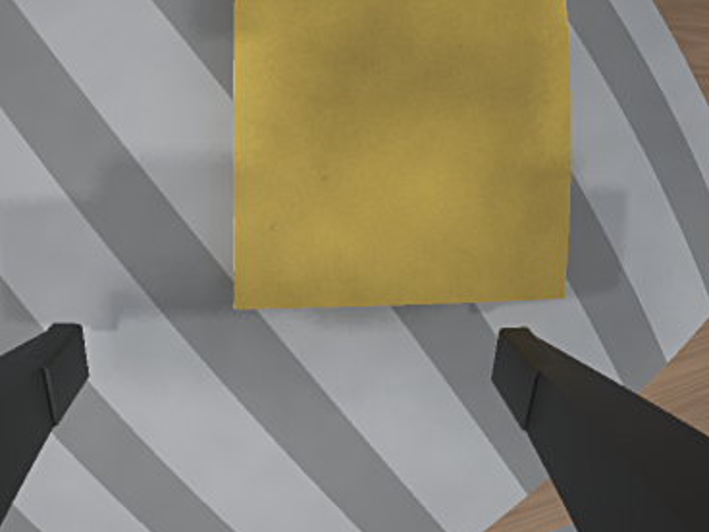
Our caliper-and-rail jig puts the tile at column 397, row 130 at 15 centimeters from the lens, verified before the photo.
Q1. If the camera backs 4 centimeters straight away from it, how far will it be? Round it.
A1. 19 centimeters

